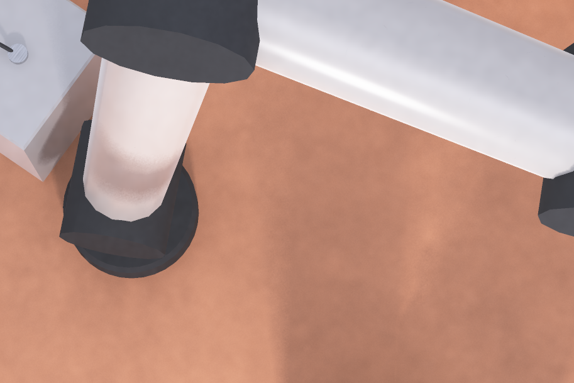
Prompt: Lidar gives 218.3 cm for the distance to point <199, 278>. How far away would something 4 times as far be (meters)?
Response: 8.732 meters

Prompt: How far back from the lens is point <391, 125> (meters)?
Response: 2.223 meters

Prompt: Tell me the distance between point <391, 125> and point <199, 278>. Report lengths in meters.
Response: 0.299 meters

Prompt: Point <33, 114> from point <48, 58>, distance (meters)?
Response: 0.067 meters

